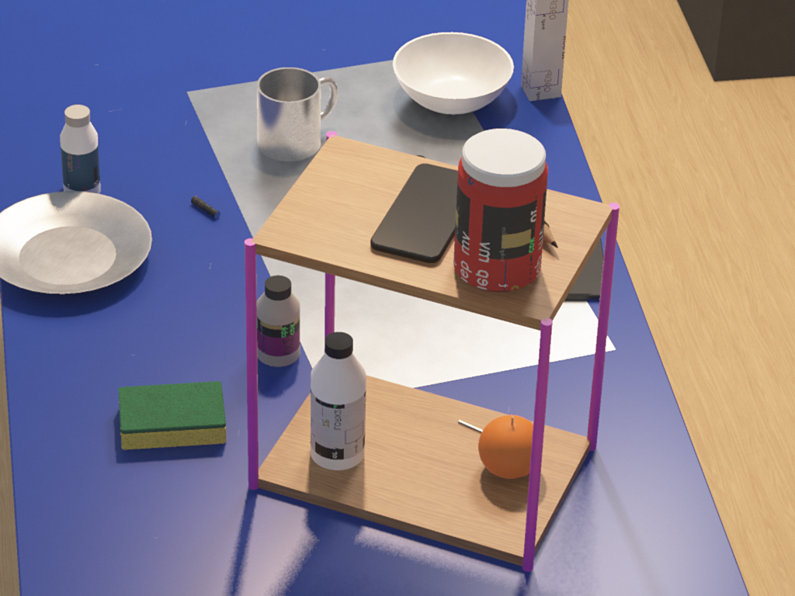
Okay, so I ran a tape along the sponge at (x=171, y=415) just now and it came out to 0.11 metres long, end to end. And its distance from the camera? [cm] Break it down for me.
Actual size ~ 11.0 cm (your figure)
Edges: (119, 418), (224, 412)
Size in the image = sqrt((224 - 119)**2 + (418 - 412)**2) = 105 px
Focal length ~ 2590 px
Depth = focal length * actual size / size in the image = 2590 * 11.0 / 105 = 271.3 cm
